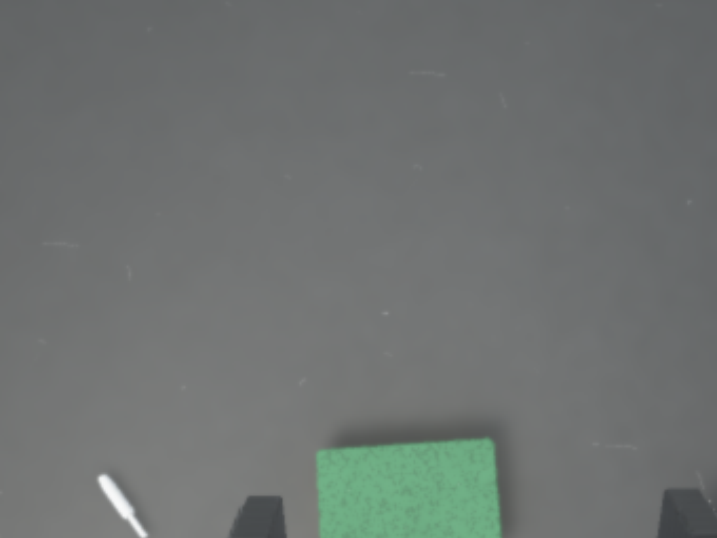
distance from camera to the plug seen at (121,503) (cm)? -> ~45 cm
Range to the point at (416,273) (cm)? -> ~47 cm
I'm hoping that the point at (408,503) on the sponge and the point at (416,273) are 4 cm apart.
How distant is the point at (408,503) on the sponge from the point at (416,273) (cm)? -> ~16 cm
